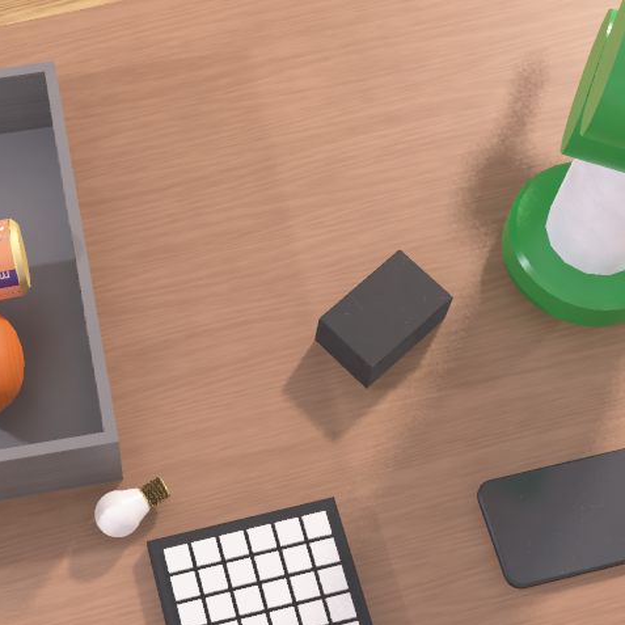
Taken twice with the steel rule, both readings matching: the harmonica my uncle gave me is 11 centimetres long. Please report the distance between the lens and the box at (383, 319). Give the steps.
True size ≈ 8.8 cm
Edges: (336, 359), (428, 276)
Size in pixels = sqrt((428 - 336)^2 + (359 - 276)^2) = 124 px
Focal length ≈ 1390 px
Distance from the camera = focal length * true size / size in pixels = 1390 * 8.8 / 124 = 98.6 cm
